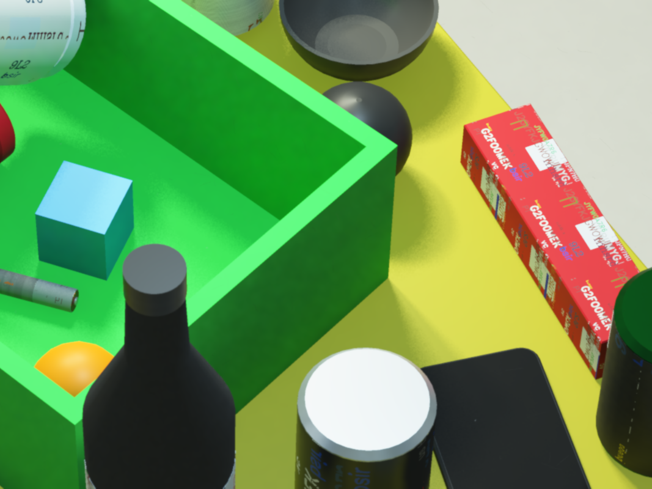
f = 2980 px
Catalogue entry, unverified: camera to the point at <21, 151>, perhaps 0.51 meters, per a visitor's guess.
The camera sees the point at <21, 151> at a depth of 1.82 meters.
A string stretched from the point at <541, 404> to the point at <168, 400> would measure 0.34 meters.
